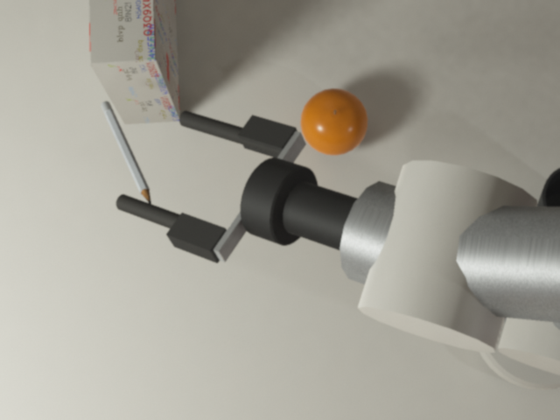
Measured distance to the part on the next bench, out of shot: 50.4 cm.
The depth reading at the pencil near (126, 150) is 103.1 cm.
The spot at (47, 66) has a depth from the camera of 127.4 cm.
